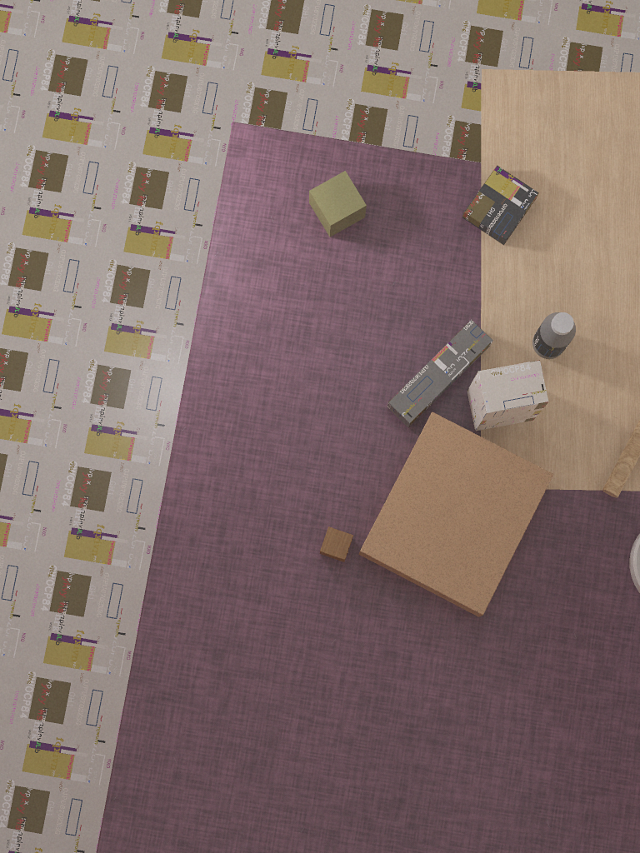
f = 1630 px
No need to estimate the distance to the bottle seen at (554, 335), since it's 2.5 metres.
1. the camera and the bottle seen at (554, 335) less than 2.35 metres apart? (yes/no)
no
